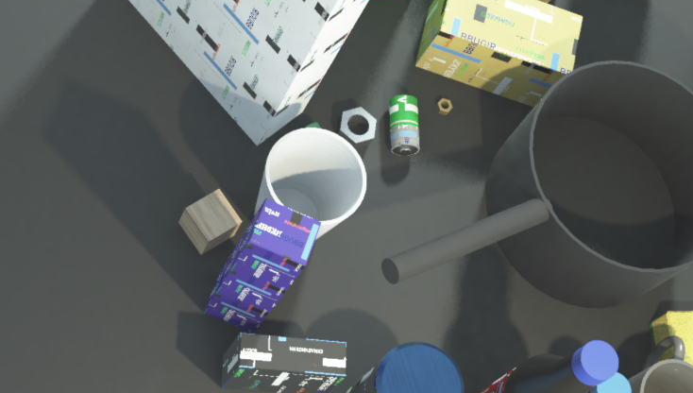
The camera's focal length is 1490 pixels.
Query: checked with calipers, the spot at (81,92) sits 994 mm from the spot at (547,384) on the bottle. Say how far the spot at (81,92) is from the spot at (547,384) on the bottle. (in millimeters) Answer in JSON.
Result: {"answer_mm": 994}
